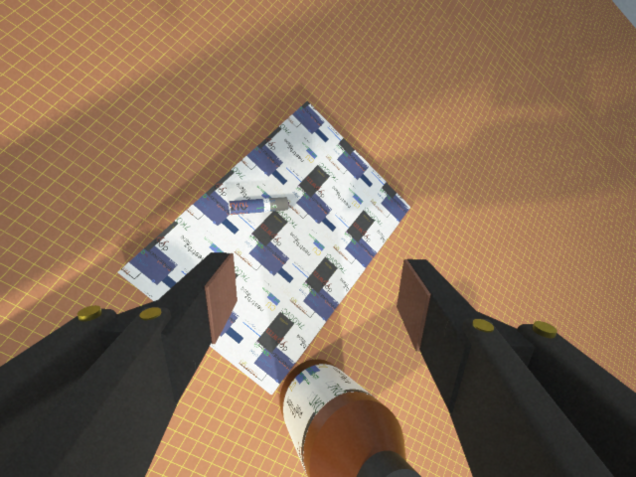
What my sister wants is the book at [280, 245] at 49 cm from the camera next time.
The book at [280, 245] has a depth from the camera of 21.7 cm.
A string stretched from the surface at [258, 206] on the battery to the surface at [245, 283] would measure 5.9 cm.
